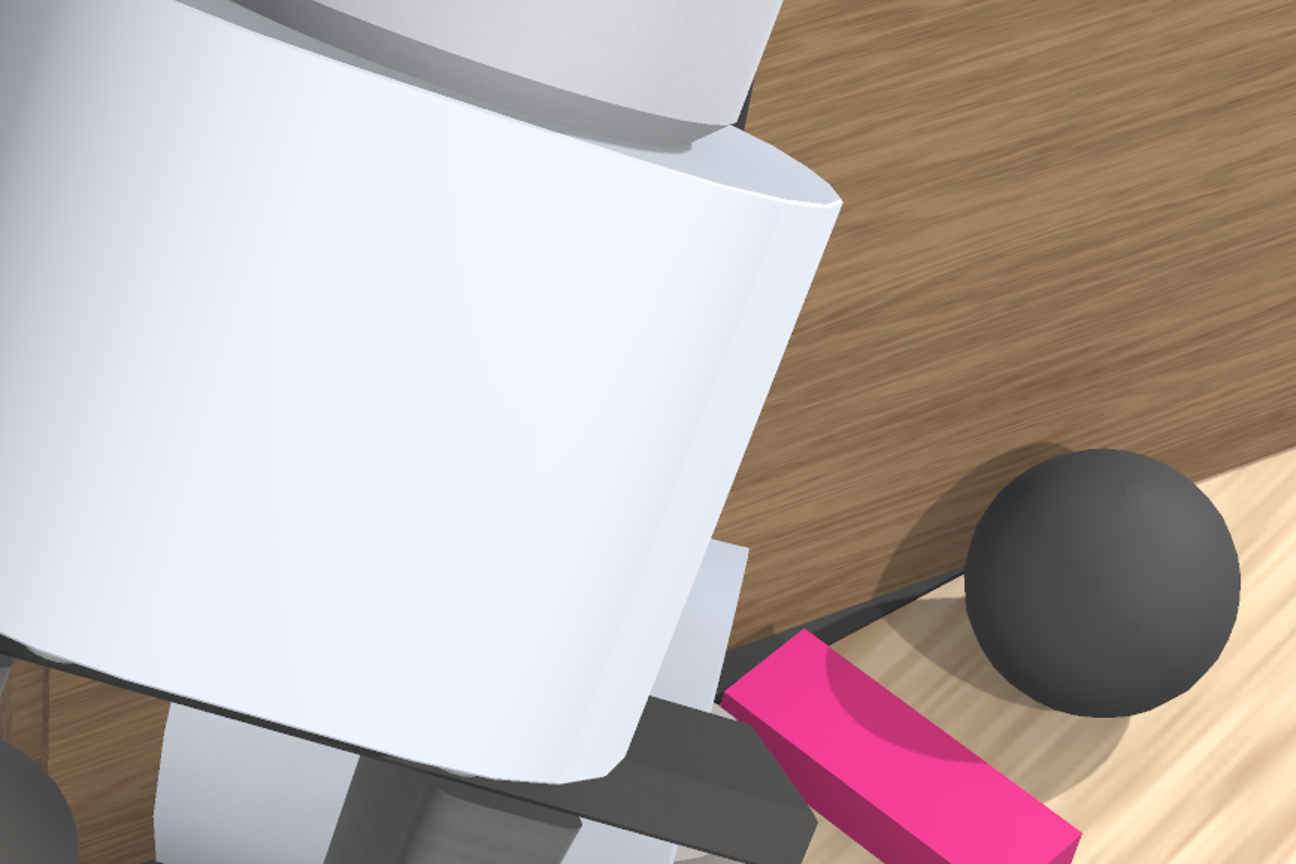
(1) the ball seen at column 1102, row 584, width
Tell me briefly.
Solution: I'd say 6.5 cm.
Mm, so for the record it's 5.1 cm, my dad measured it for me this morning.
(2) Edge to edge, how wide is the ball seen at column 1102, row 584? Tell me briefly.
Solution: 5.1 cm, as you mentioned.
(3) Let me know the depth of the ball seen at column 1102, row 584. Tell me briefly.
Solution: The depth is 64.6 cm.
